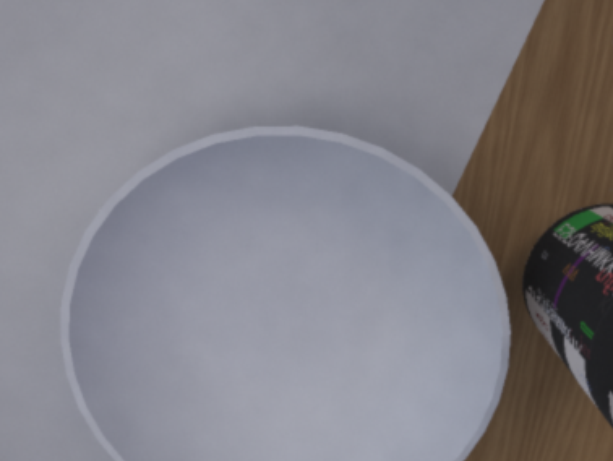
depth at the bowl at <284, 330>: 10 in
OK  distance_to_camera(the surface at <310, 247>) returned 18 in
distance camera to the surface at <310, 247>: 18 in
